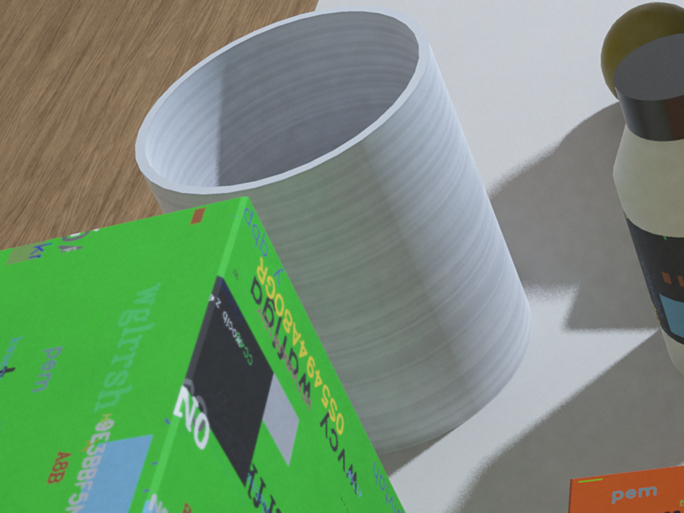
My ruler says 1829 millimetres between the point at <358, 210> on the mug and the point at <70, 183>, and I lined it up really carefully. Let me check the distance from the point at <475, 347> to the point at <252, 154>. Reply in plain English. It comes to 95 millimetres.
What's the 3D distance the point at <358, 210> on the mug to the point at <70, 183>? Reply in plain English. I'll go with the given 1829 millimetres.
